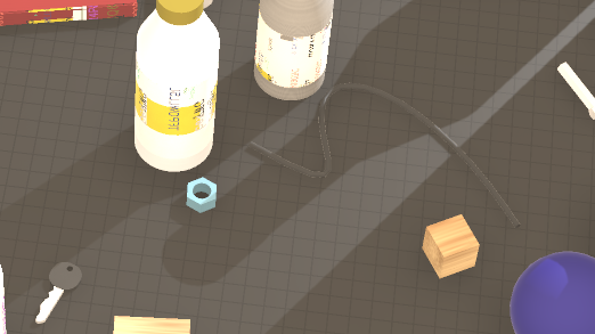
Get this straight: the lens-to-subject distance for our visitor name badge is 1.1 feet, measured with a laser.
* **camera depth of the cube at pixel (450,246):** 5.5 feet
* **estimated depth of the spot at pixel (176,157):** 5.6 feet
